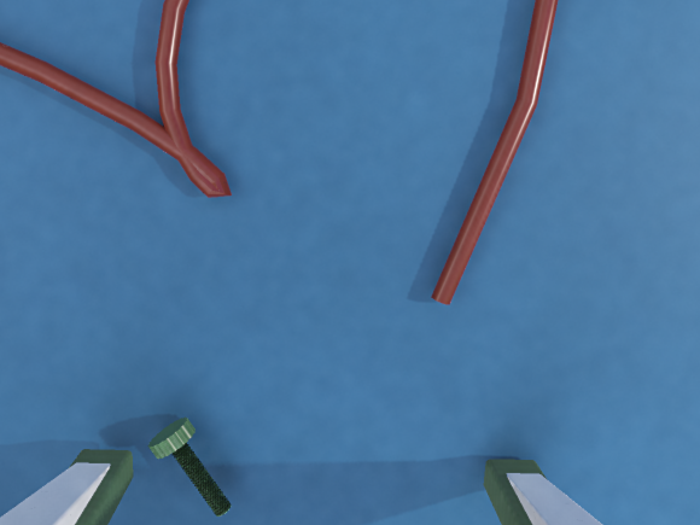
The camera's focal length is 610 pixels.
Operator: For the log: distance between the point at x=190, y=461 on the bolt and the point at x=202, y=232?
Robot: 4.8 cm
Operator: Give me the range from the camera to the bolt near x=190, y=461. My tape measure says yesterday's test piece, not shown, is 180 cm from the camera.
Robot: 12.6 cm
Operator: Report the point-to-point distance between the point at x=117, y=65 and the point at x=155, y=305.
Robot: 4.8 cm
